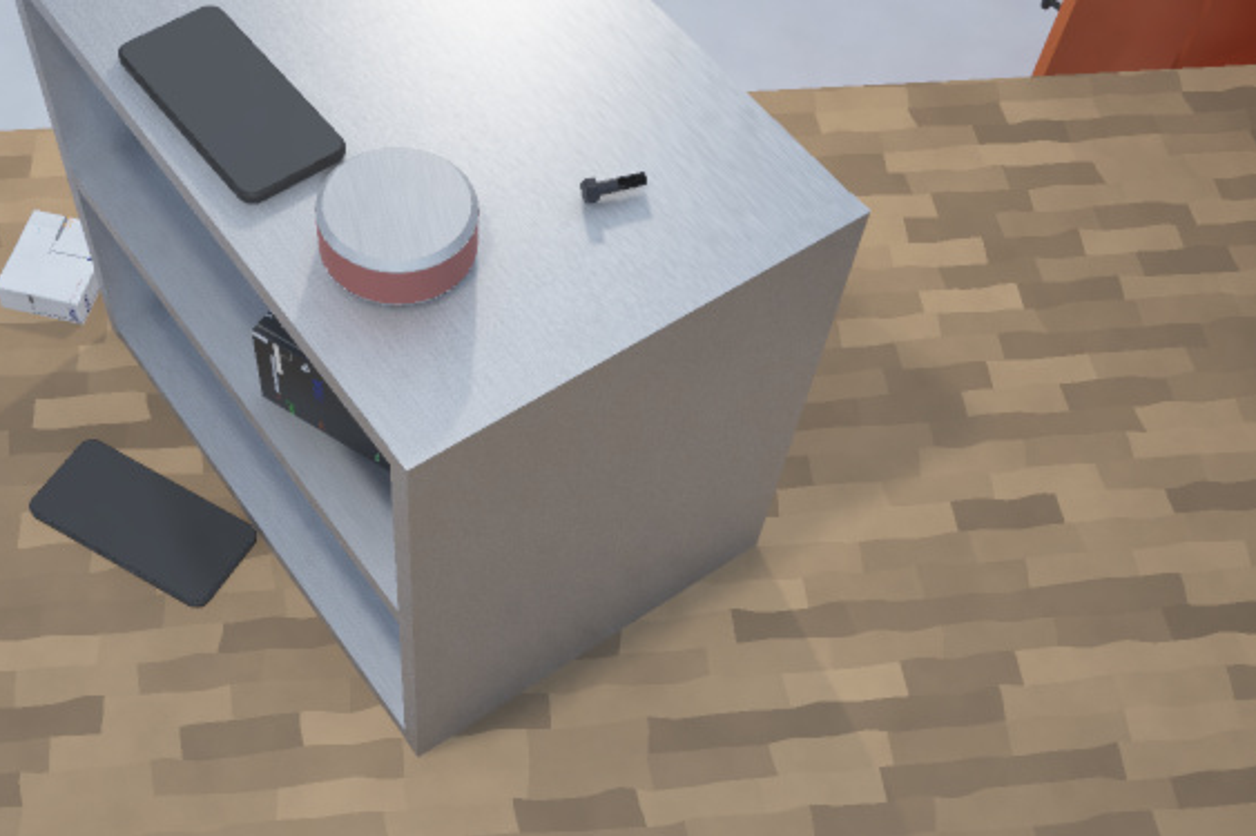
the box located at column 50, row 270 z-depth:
1273 millimetres
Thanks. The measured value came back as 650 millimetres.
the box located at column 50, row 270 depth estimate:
650 millimetres
